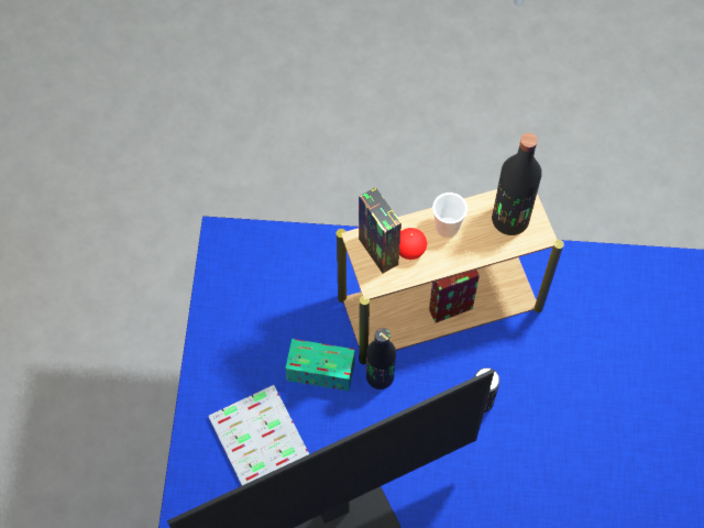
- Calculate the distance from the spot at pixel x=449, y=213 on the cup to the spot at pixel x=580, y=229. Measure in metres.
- 1.46 m
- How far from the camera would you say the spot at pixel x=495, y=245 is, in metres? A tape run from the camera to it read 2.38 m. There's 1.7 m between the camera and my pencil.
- 2.38 m
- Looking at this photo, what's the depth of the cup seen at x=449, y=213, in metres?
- 2.39 m
